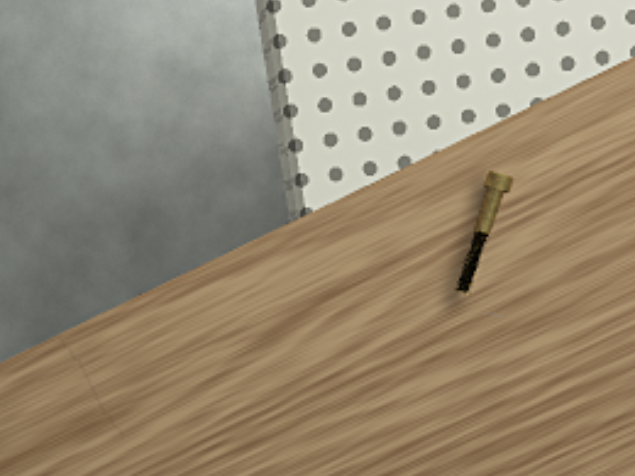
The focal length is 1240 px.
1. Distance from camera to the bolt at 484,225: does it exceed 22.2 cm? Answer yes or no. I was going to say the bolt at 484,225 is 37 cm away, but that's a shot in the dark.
Yes.
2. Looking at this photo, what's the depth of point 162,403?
30 cm.
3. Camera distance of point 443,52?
30.3 cm.
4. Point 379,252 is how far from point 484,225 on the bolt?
2.5 cm.
